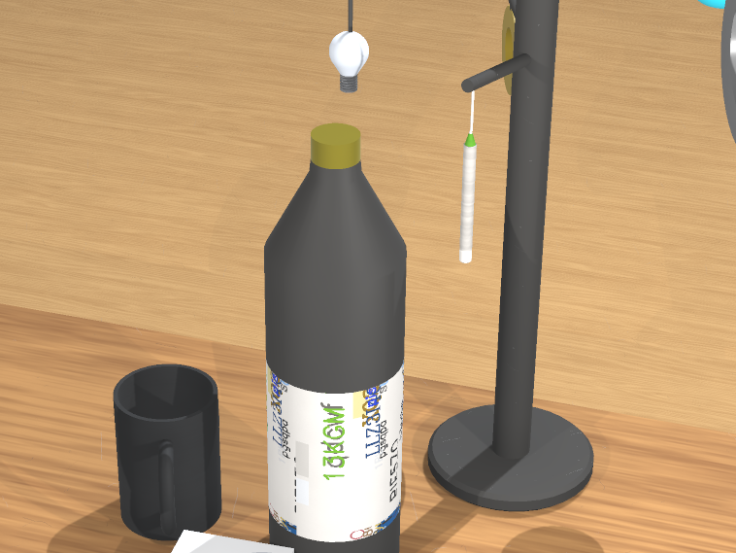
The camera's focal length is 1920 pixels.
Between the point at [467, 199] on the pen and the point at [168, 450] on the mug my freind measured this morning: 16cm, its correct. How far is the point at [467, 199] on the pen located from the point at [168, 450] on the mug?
16cm.
